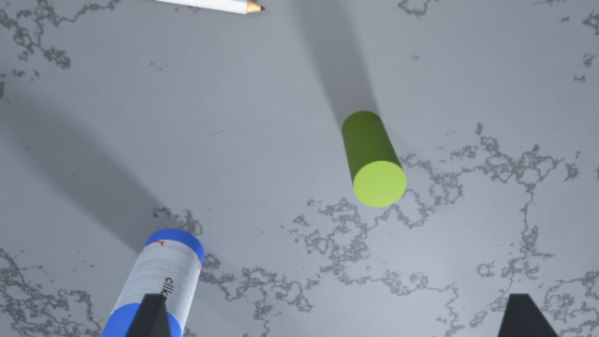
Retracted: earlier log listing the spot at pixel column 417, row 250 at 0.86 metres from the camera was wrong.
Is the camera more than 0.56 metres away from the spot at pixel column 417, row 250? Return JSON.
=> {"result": false}
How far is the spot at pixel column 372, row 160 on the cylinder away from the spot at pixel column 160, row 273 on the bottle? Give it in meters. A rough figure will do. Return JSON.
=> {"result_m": 0.17}
